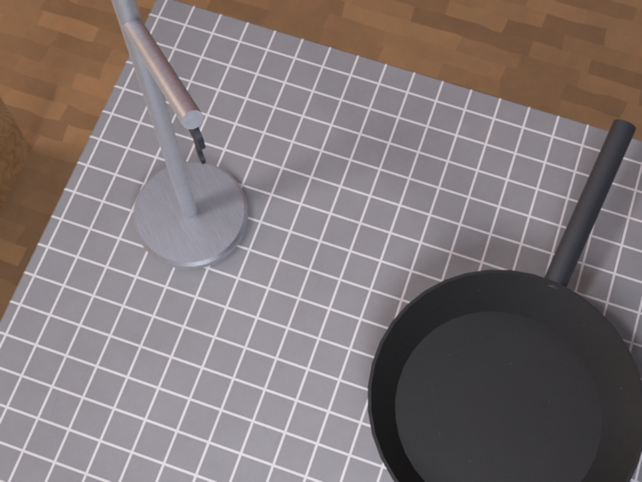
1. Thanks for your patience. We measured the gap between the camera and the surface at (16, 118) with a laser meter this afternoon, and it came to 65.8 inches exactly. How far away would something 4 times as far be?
263.2 inches
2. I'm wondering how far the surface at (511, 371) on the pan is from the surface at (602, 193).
7.2 inches
